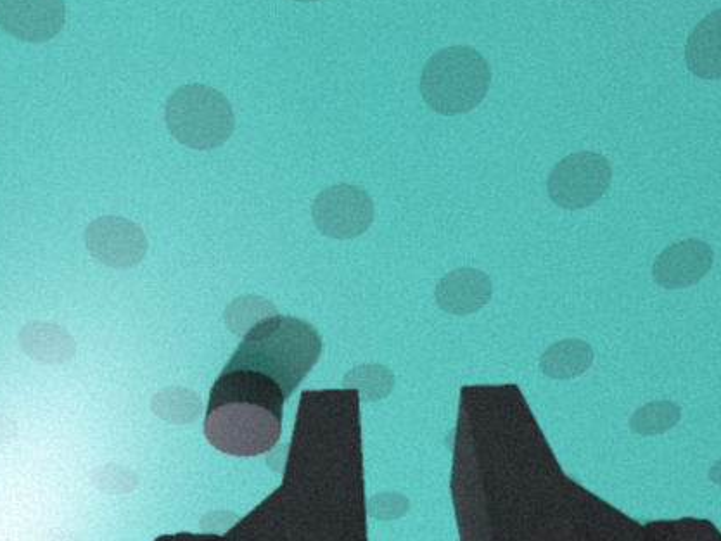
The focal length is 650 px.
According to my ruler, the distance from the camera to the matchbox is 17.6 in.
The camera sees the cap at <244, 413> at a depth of 6.4 in.
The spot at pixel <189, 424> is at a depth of 7 in.
